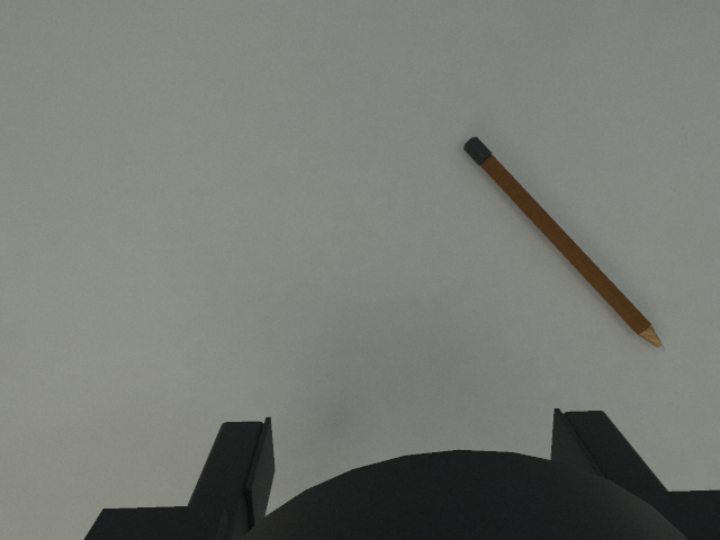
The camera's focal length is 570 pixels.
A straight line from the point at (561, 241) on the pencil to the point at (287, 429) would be 12.8 cm long.
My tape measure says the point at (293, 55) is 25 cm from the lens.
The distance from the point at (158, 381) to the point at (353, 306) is 7.7 cm.
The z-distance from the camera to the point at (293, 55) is 25 cm.
